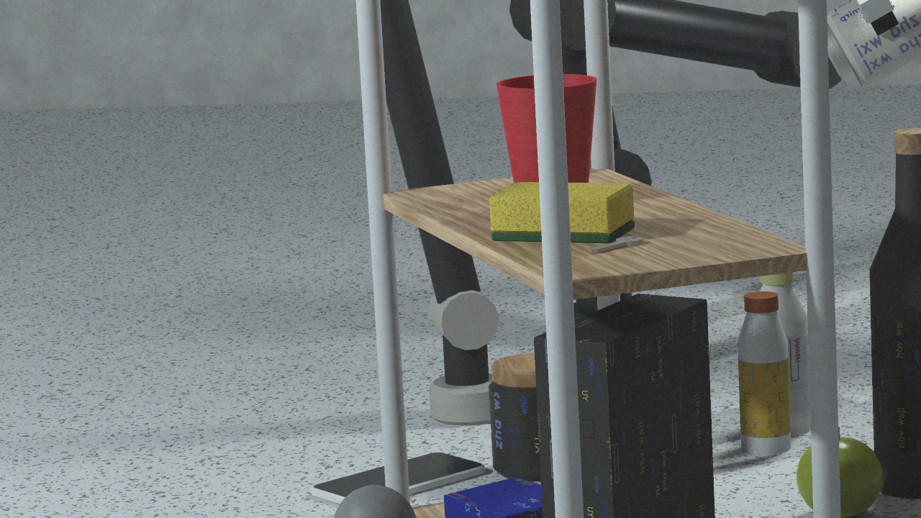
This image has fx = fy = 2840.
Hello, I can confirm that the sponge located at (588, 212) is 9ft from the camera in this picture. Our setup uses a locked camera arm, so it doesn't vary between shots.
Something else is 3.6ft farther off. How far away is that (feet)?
12.6ft
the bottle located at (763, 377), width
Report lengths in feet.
0.2ft
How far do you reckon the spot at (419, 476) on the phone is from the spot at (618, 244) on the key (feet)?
2.2ft
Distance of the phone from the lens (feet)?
10.8ft
